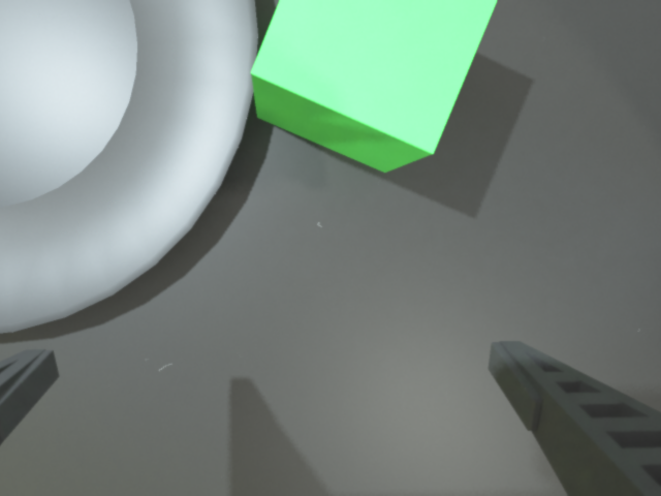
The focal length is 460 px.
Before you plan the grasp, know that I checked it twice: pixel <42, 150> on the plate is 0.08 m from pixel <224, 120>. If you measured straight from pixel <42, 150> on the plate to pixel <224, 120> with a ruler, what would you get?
0.08 m
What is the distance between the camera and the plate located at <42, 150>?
0.189 m
